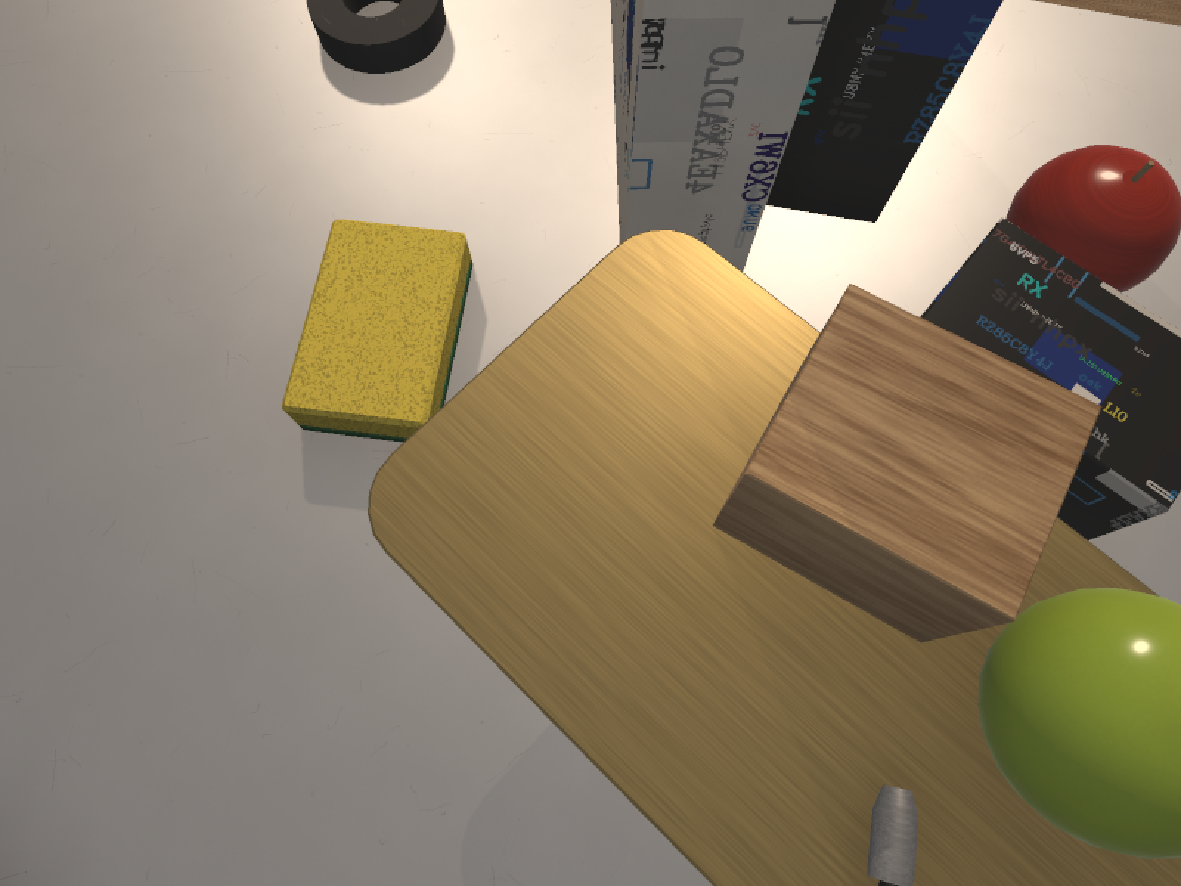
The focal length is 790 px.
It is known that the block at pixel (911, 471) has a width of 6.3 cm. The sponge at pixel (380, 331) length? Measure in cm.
It's 8.4 cm long.
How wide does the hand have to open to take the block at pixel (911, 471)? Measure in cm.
6.3 cm
